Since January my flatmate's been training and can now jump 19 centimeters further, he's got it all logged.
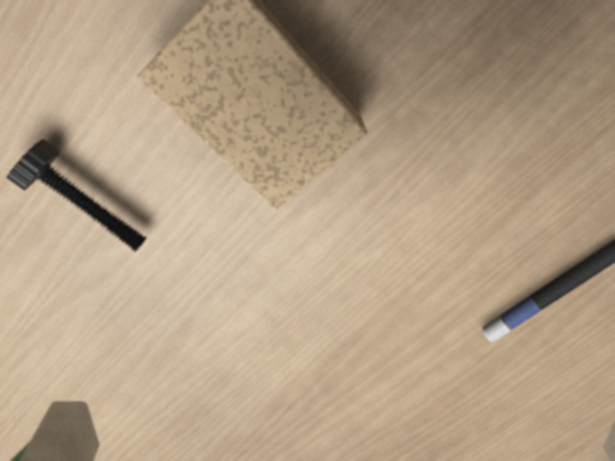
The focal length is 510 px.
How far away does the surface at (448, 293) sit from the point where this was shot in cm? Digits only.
22.8

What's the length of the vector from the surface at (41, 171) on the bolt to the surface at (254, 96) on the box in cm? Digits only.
8.4

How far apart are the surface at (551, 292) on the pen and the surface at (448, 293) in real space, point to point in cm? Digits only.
4.3

